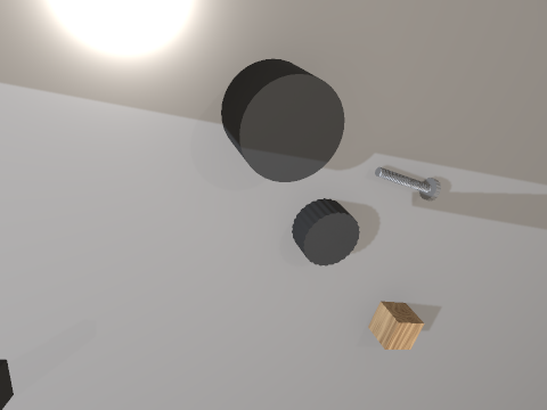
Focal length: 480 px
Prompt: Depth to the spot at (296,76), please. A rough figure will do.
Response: about 17 cm

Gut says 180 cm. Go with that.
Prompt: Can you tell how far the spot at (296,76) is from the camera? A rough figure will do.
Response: about 17 cm

